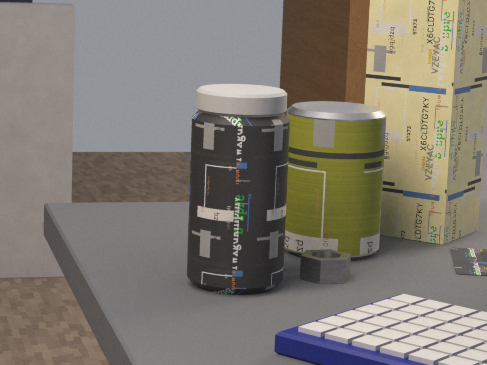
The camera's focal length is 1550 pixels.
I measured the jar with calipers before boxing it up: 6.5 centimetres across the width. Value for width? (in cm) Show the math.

Physical size ≈ 6.5 cm (as stated)
So the width is 6.5 cm.
